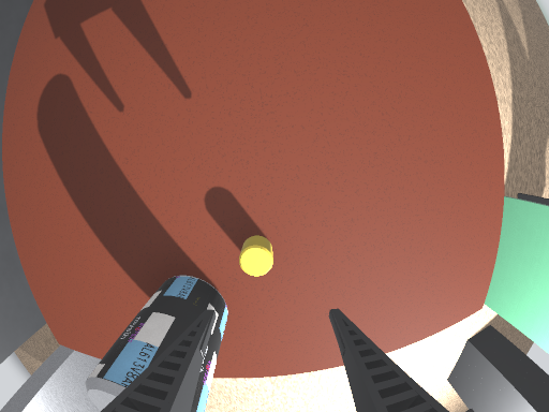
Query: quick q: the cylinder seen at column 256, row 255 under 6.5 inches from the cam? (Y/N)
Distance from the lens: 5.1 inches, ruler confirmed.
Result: Y
